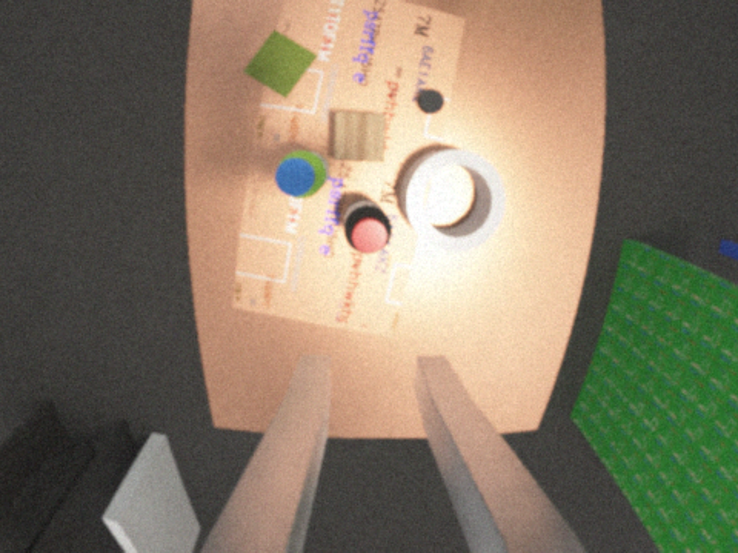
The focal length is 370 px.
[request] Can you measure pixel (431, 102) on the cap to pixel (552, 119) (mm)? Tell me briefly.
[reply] Taking depth into account, pixel (431, 102) on the cap and pixel (552, 119) are 161 mm apart.
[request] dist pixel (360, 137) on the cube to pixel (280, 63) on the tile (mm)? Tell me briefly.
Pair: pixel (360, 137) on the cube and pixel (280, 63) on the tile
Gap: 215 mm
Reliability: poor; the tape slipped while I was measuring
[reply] Between pixel (360, 137) on the cube and pixel (280, 63) on the tile, the distance is 133 mm.
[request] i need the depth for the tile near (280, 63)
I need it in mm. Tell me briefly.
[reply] The range from the camera to the tile near (280, 63) is 350 mm.
